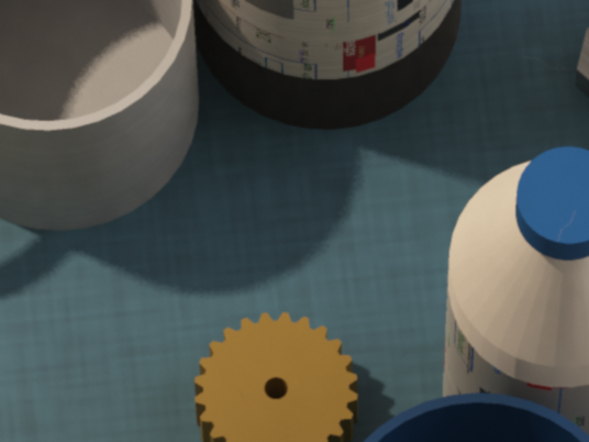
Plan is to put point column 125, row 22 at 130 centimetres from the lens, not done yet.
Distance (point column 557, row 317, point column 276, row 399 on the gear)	14 centimetres
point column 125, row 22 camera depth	175 centimetres
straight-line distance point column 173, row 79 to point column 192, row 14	2 centimetres
